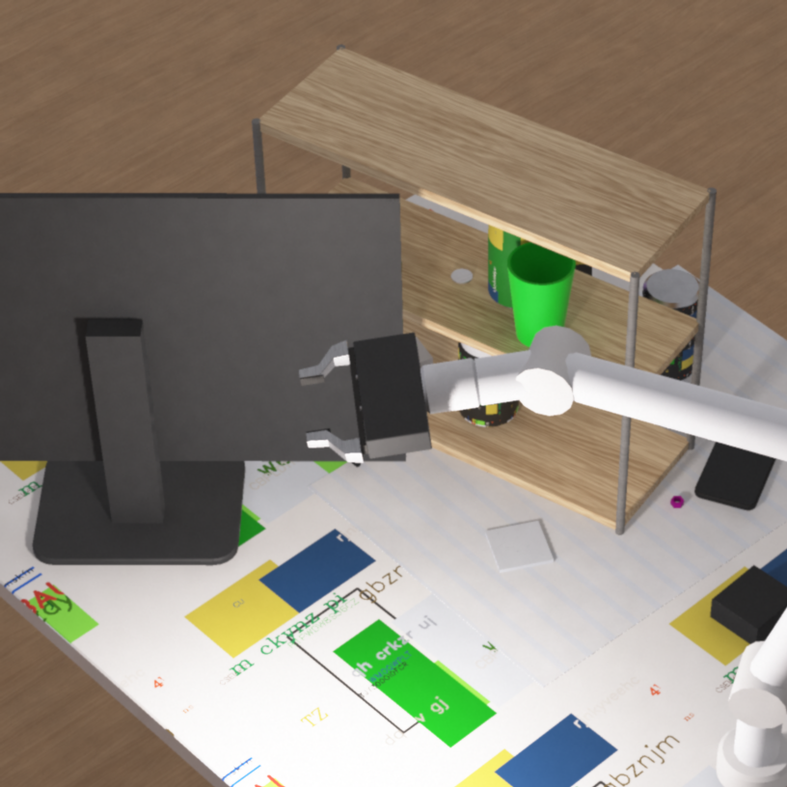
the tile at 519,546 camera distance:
2.76 m
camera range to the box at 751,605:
2.67 m
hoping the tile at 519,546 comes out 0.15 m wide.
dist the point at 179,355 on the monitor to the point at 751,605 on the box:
0.64 m
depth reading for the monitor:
2.64 m
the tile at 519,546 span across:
0.06 m
